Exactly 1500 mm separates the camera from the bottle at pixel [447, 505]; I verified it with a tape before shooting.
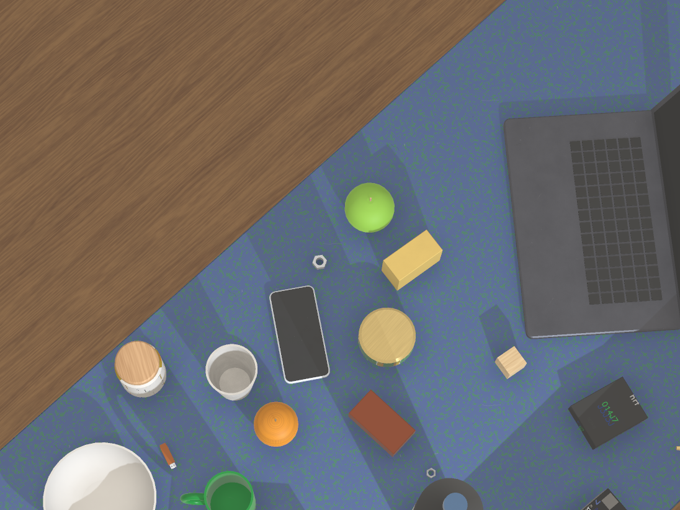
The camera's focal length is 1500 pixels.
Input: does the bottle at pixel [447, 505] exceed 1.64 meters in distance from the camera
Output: no
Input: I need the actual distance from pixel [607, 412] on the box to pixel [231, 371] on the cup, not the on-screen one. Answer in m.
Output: Straight line: 0.44 meters.
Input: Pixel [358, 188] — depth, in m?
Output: Depth: 1.8 meters.
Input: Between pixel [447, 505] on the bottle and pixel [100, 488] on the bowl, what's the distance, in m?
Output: Straight line: 0.45 meters.
